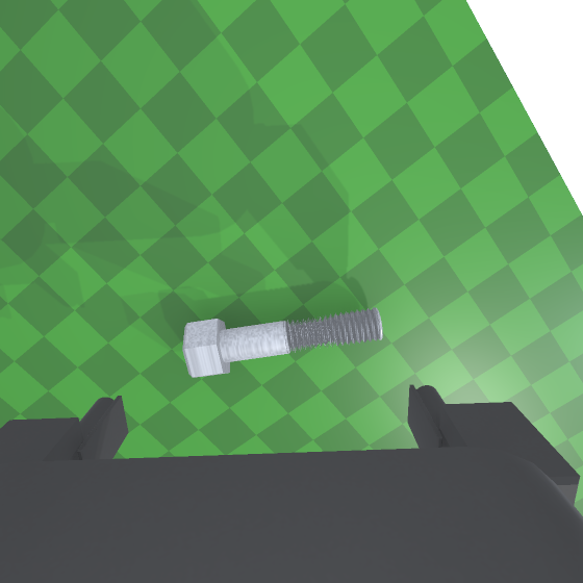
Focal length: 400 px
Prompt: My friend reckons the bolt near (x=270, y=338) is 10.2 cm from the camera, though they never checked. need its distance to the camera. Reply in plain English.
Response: The camera sees the bolt near (x=270, y=338) at a depth of 13.7 cm.

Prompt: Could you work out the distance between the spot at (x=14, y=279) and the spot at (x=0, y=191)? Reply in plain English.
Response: Straight-line distance, the spot at (x=14, y=279) to the spot at (x=0, y=191): 3.1 cm.

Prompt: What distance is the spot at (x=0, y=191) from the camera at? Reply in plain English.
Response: In camera coordinates, the spot at (x=0, y=191) has a depth of 13.4 cm.

